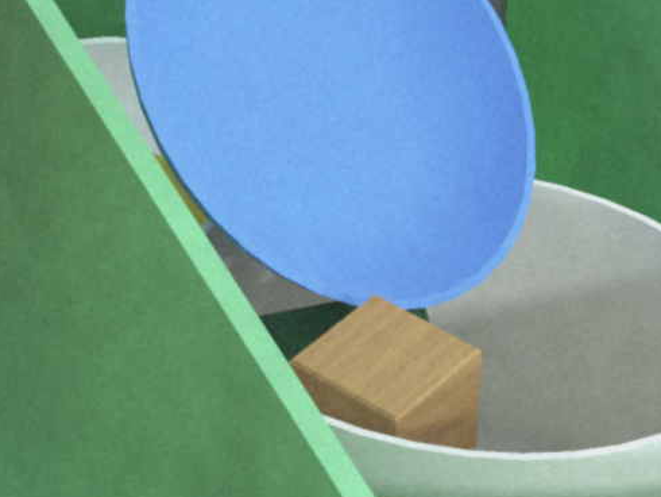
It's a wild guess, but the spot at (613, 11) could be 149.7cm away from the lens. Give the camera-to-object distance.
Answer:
108.3cm
